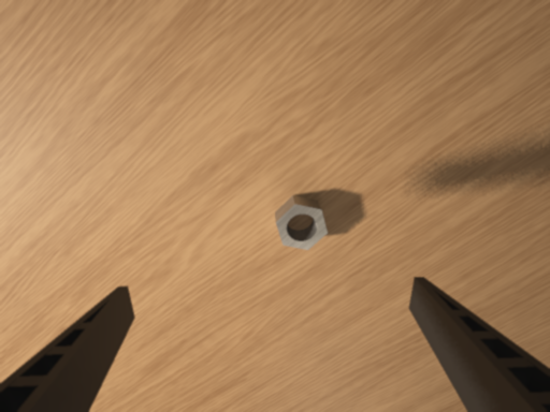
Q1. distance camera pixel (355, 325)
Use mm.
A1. 217

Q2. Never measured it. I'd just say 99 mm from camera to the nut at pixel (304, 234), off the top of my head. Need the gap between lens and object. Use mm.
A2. 180

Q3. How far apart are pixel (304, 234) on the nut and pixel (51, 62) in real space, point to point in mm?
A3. 152

